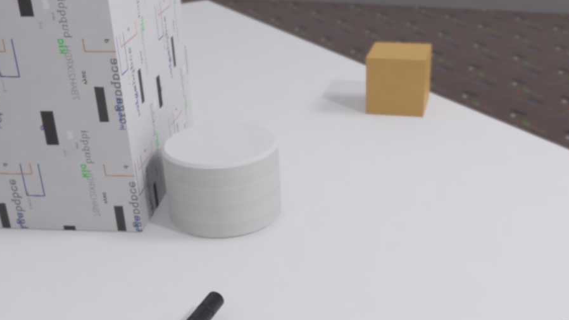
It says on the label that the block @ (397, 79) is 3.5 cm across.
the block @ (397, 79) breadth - 3.5 cm
